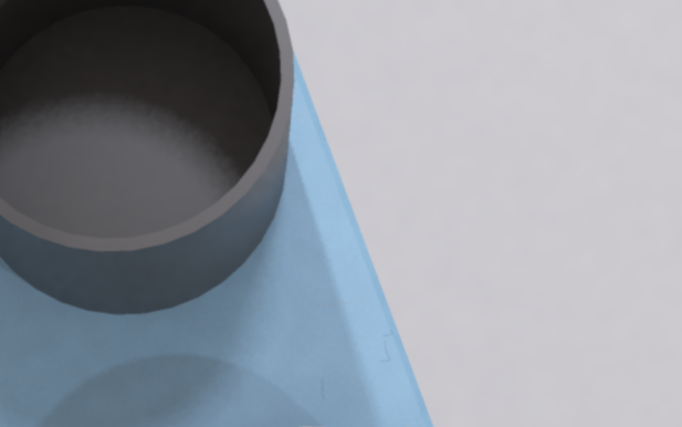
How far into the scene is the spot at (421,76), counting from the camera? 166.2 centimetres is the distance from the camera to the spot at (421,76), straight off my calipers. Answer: 166.2 centimetres
